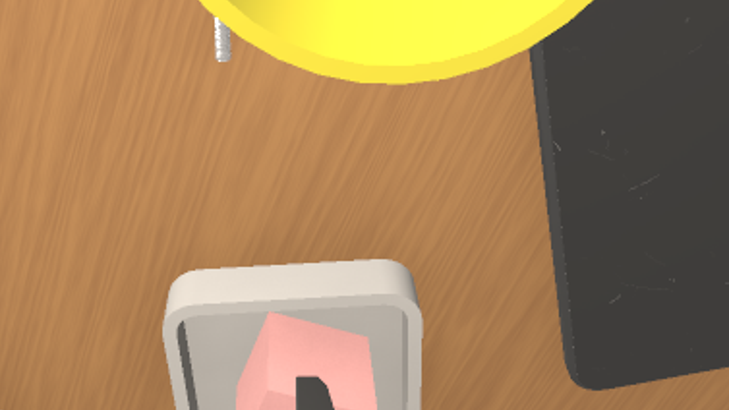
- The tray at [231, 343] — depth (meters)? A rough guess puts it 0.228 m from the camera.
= 0.266
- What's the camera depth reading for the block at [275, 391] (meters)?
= 0.233
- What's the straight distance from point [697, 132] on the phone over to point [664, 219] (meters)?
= 0.028
